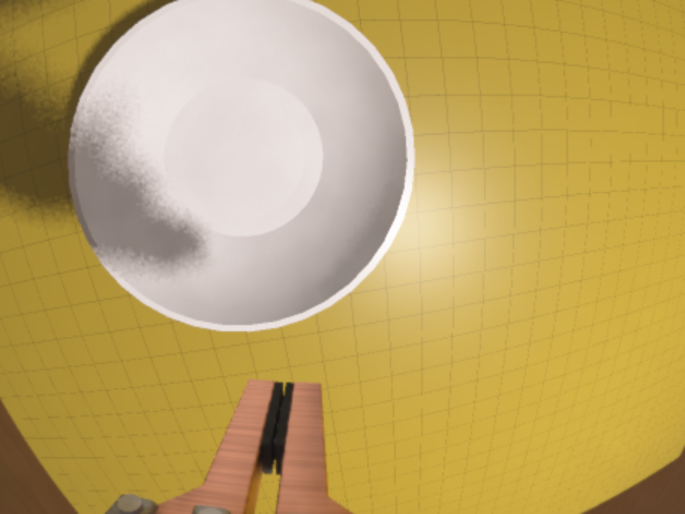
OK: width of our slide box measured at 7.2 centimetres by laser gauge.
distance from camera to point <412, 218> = 20 centimetres.
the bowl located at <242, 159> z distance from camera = 17.3 centimetres.
